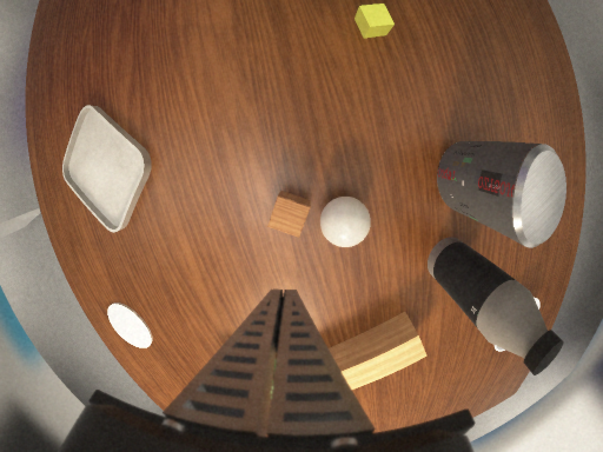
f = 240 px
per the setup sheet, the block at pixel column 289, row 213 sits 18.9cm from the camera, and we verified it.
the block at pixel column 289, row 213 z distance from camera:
18.9cm
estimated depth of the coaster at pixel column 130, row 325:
26.9cm
